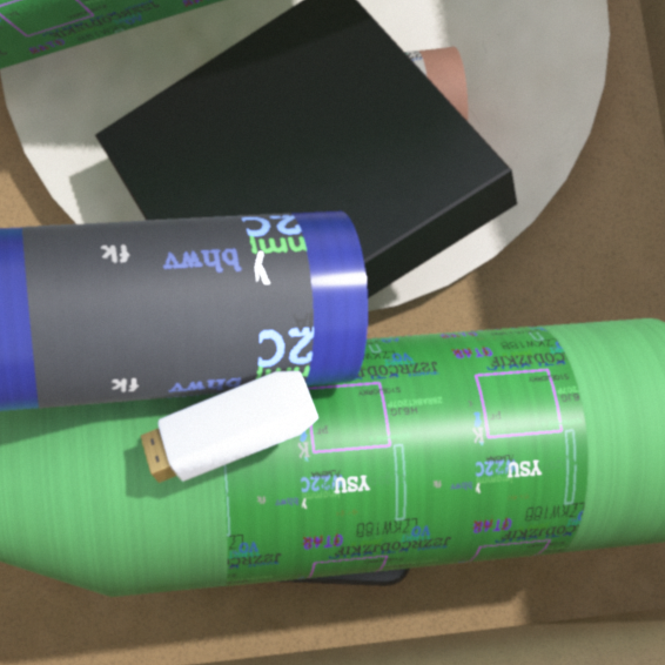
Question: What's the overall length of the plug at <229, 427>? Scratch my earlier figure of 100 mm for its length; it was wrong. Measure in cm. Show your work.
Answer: Depth ≈ 28.8 cm
Edges: (147, 460), (308, 394)
Size in the image = sqrt((308 - 147)^2 + (460 - 394)^2) = 174 px
Focal length ≈ 1070 px
True size = depth * size in the image / focal length = 28.8 * 174 / 1070 = 4.7 cm
